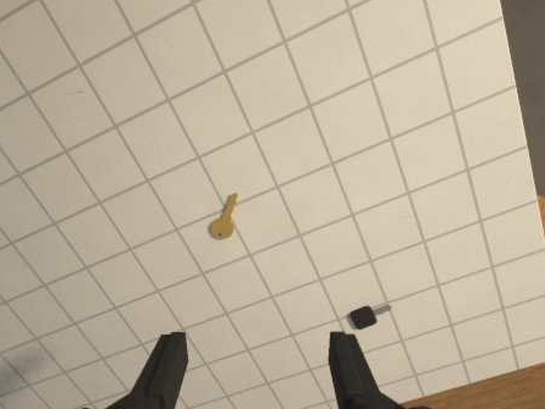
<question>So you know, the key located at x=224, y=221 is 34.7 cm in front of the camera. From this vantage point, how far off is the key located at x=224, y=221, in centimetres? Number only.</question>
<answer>34.7</answer>
